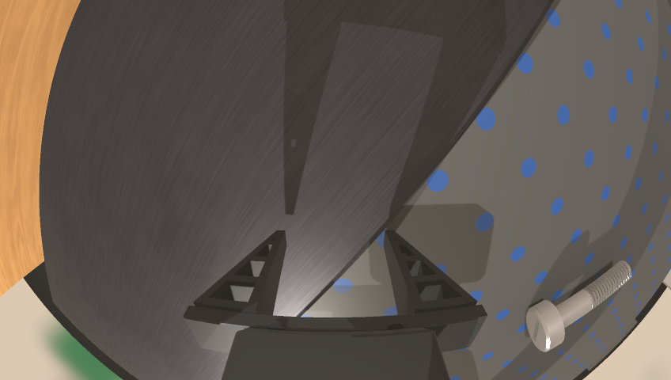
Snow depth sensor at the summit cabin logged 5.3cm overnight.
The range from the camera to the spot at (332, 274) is 14.4cm.
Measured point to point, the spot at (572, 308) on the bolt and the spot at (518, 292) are 5cm apart.
